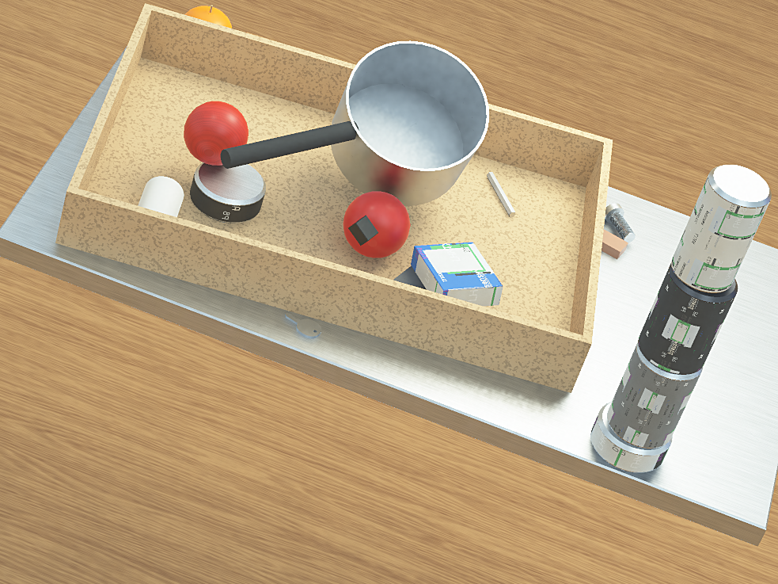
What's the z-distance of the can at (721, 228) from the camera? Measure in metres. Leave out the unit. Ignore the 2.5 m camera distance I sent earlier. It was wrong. 2.33
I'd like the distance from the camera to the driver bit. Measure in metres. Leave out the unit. 2.85
